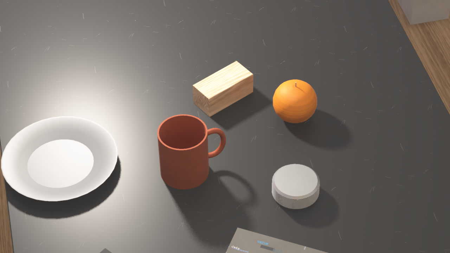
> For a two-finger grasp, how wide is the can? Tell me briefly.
I'd estimate 0.08 meters.
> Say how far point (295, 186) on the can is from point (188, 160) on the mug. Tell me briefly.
Roughly 0.2 meters.
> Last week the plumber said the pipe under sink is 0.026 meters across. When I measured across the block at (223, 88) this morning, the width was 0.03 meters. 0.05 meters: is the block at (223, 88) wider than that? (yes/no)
No
